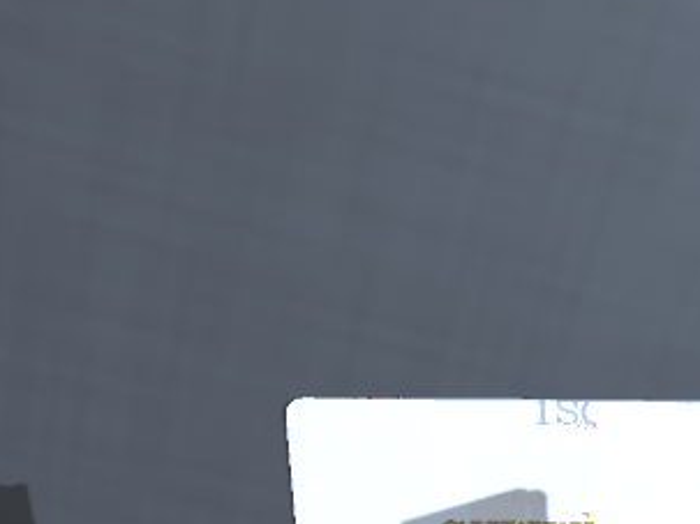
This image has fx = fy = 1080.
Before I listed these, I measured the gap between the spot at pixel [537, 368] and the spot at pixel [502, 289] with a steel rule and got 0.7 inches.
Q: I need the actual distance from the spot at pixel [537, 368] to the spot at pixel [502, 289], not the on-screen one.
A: Straight-line distance, the spot at pixel [537, 368] to the spot at pixel [502, 289]: 0.7 inches.
